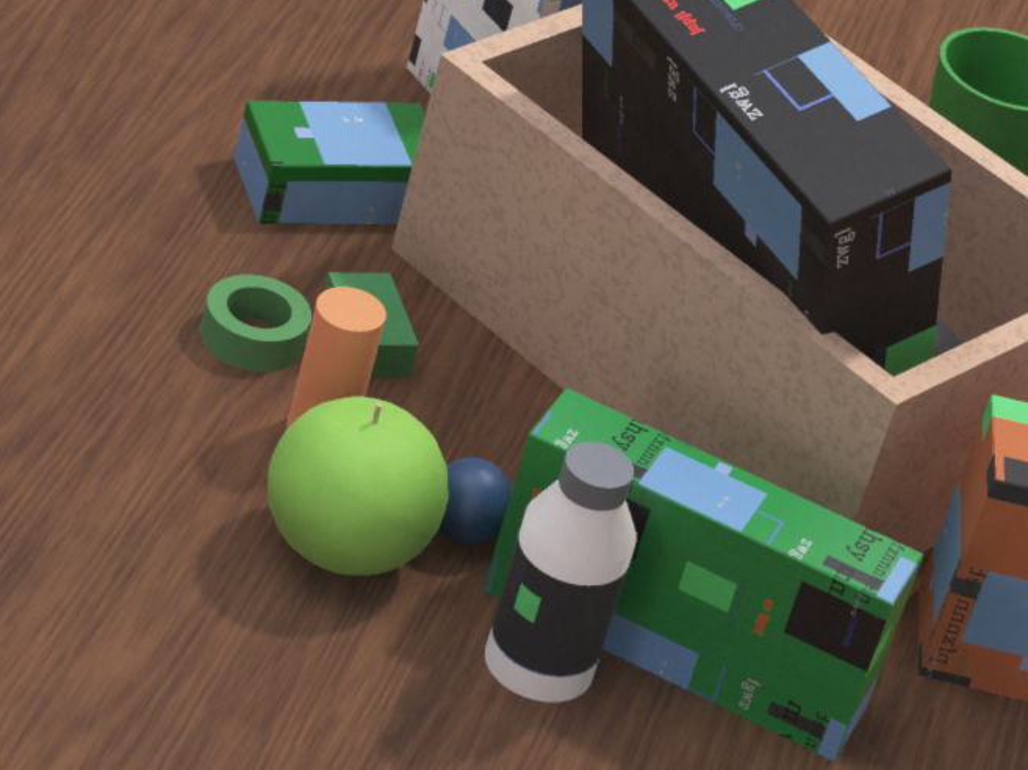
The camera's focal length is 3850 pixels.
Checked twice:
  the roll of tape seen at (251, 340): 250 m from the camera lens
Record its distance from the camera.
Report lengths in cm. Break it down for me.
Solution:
250 m can't be right, so I'll go by the picture.
Real span ~ 4.9 cm
Edge pixels: (205, 311), (305, 336)
Apparent span = sqrt((305 - 205)**2 + (336 - 311)**2) = 103 px
Depth = focal length * real span / apparent span = 3850 * 4.9 / 103 = 183.2 cm
